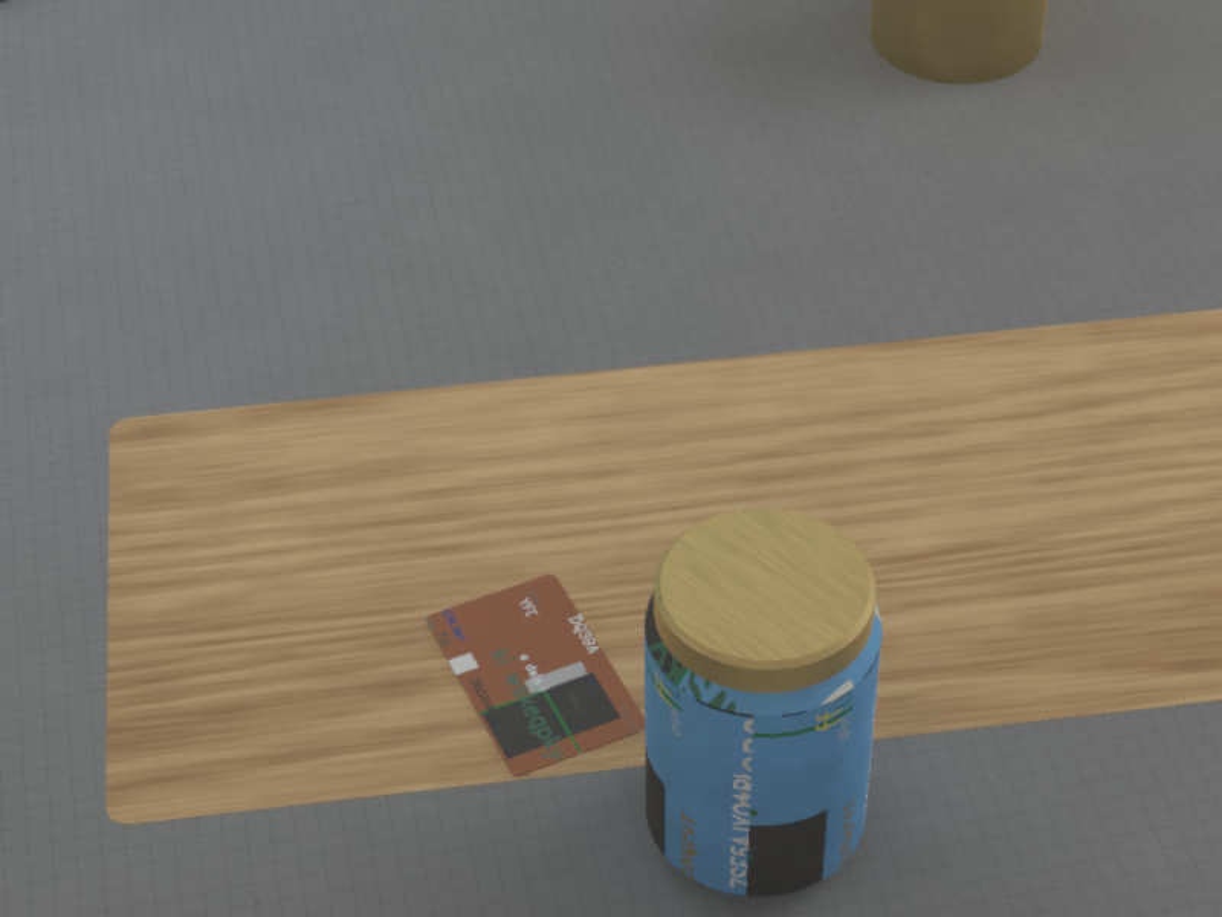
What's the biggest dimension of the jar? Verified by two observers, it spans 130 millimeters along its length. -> 130 millimeters
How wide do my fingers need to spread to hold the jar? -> about 73 millimeters
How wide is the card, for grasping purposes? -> about 53 millimeters
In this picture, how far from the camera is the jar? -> about 781 millimeters
